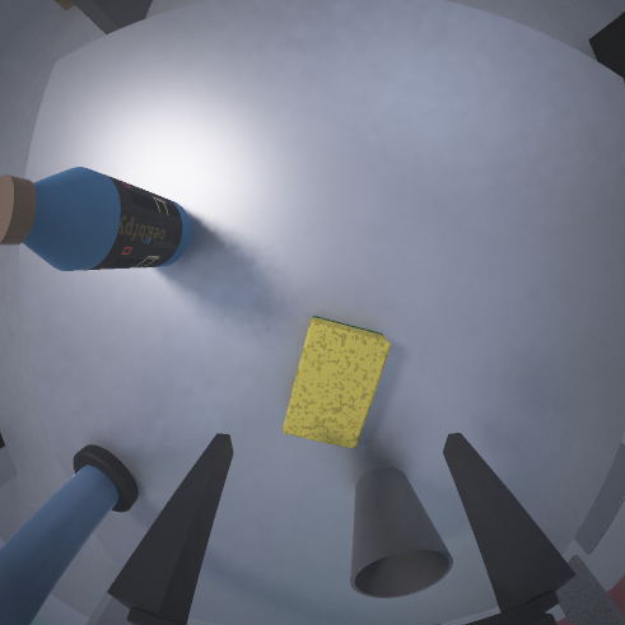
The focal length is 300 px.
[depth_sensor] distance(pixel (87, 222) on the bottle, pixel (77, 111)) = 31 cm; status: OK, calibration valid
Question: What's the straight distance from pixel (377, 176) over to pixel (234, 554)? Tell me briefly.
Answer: It comes to 53 cm.

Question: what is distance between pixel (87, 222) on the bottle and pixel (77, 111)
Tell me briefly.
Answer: From what you told me, 31 cm.

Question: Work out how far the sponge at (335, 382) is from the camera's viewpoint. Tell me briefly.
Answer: That's 25 cm.

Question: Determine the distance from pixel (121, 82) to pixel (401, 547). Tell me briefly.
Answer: I get 56 cm.

